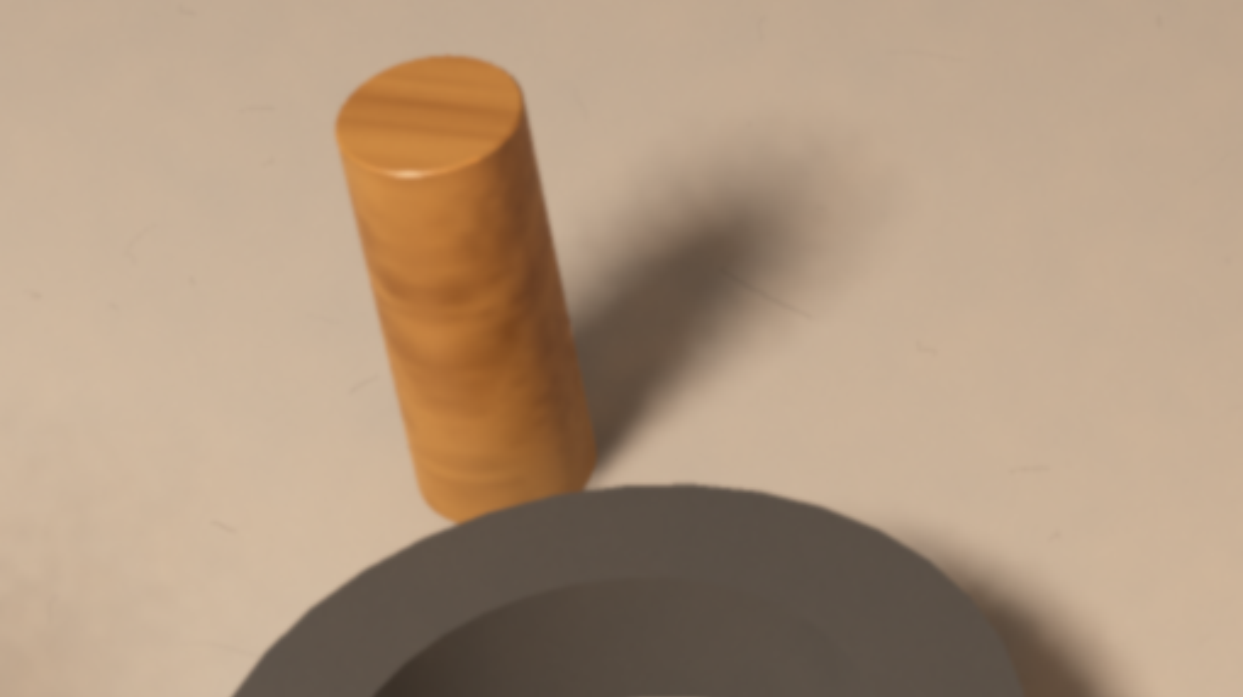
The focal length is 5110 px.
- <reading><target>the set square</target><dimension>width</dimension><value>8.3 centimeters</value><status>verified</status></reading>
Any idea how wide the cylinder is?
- 3 centimeters
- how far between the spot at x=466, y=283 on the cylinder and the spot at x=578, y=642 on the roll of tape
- 5 centimeters
